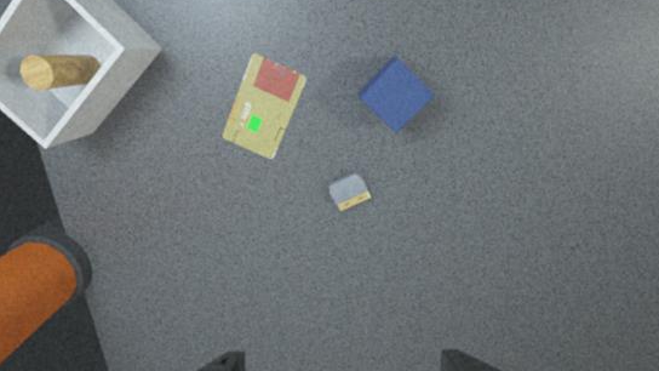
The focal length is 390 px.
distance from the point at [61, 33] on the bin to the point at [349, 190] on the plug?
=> About 306 mm, straight-line.
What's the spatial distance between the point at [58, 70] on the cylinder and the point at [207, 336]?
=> Somewhere around 320 mm.
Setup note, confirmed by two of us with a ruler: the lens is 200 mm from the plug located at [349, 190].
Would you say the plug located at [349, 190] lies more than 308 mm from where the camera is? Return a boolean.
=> false
